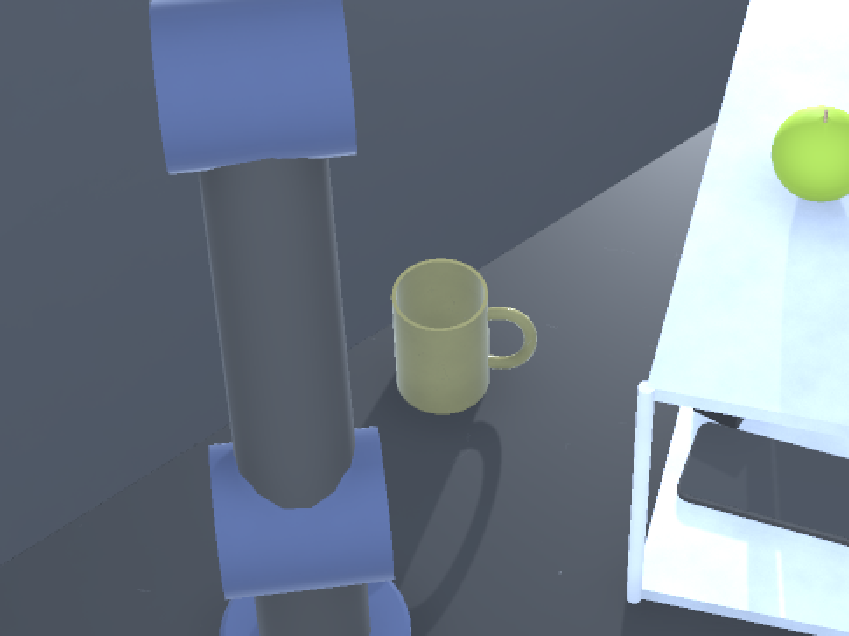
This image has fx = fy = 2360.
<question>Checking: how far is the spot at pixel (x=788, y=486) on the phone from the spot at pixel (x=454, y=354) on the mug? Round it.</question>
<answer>0.3 meters.</answer>
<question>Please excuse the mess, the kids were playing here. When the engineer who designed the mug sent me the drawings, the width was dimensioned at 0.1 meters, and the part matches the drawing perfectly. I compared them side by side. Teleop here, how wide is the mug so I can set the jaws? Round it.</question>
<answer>0.1 meters.</answer>
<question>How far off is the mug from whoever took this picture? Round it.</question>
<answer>1.6 meters.</answer>
